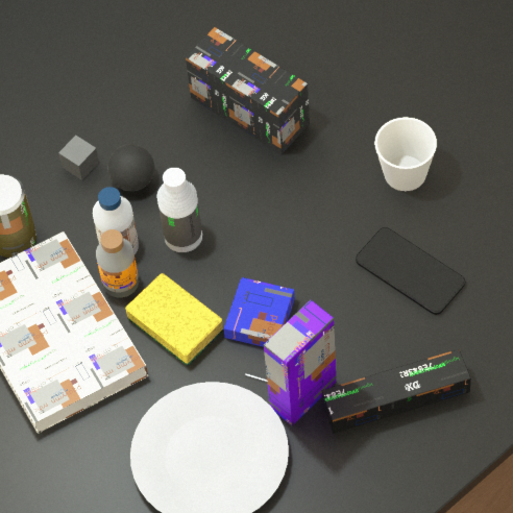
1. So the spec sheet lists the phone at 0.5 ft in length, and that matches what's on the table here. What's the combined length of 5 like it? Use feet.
2.5 ft
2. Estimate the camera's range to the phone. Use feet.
10.2 ft
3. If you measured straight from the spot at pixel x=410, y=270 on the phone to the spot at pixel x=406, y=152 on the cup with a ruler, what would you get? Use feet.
0.7 ft
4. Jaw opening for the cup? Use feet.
0.3 ft
